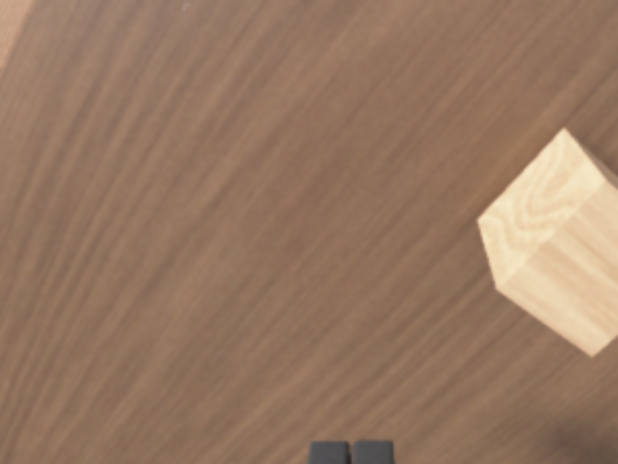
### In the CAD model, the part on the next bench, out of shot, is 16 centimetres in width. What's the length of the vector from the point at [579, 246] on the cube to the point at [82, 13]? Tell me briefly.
Looks like 11.9 centimetres.

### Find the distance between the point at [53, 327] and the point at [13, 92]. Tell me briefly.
They're about 7.2 centimetres apart.

